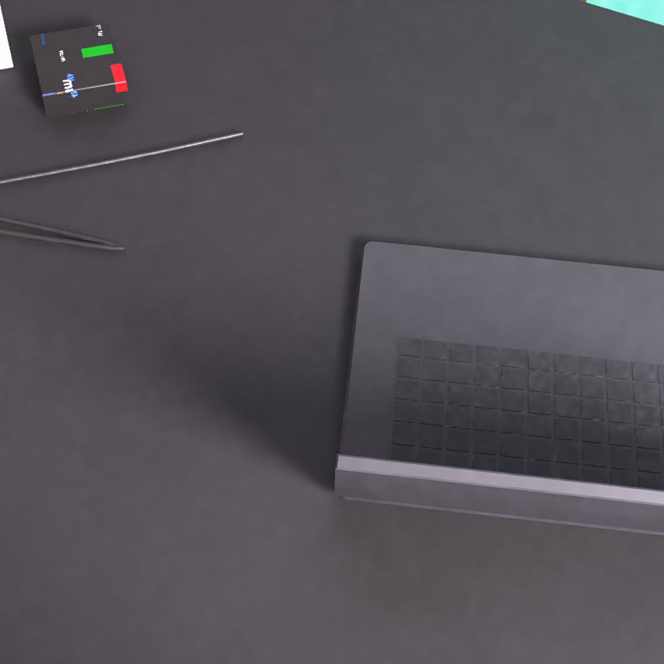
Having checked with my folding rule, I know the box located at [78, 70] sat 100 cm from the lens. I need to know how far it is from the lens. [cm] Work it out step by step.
Distance = 100.0 cm (your figure)
There's nothing to calculate: the depth is 100.0 cm.
